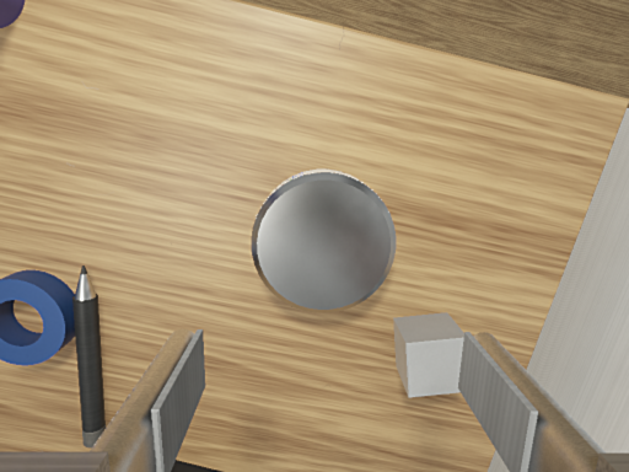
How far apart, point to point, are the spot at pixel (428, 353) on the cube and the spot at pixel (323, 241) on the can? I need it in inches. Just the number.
3.7
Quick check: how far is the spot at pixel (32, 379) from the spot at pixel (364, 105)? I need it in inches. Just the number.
11.7
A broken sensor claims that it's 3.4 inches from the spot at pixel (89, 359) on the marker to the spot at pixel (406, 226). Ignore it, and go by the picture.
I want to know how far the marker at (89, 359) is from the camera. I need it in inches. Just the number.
10.4
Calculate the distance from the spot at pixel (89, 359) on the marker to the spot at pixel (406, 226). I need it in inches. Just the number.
9
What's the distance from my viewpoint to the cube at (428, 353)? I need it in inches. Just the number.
9.5
